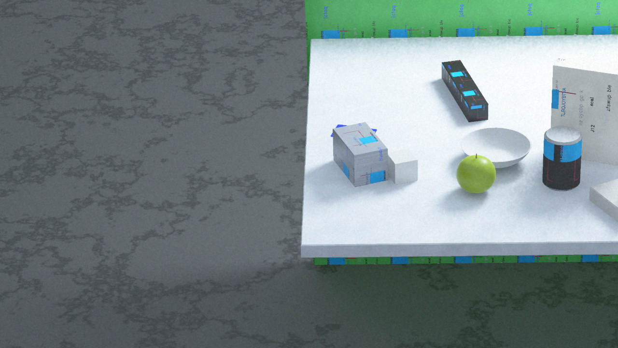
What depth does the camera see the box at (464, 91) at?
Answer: around 13.8ft
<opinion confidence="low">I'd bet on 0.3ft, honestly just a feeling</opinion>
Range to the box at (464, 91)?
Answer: around 13.8ft
